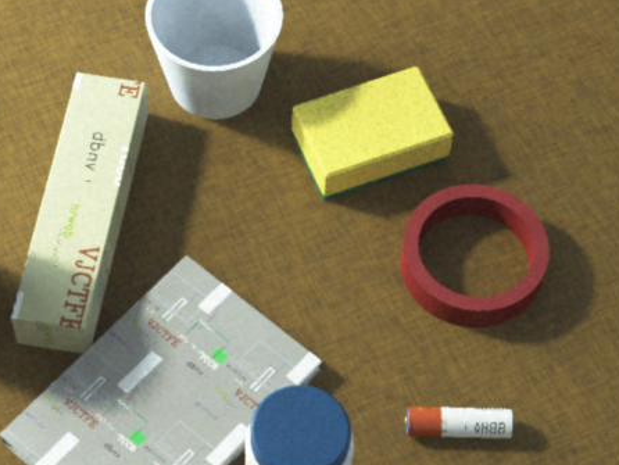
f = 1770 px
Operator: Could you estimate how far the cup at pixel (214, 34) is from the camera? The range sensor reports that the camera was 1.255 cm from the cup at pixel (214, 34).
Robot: It looks closer to 1.255m, so I'd double-check that 1.255 cm.
